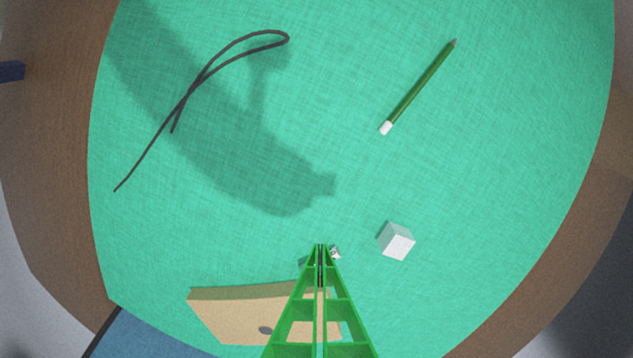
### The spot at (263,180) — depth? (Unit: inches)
9.2 inches

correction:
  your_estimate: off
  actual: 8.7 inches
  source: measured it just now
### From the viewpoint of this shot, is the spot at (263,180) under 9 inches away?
Yes

